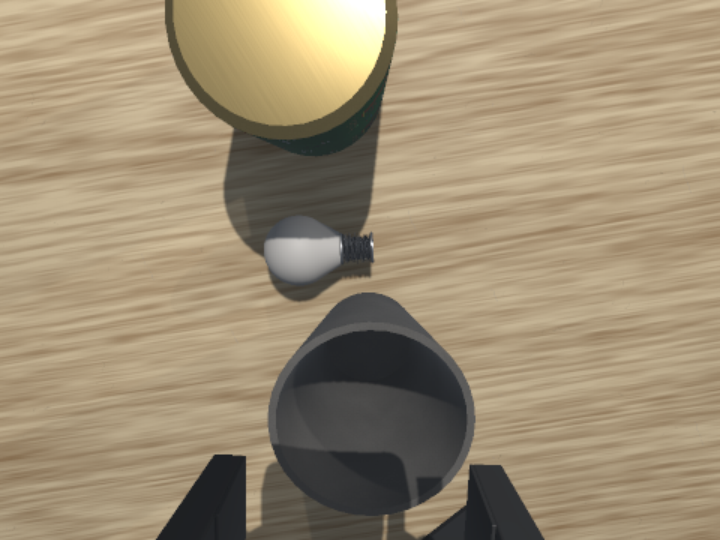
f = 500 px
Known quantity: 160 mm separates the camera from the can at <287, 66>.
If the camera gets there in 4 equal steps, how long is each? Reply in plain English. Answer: That would be 40 mm.
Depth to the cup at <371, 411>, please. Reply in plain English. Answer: The depth is 260 mm.
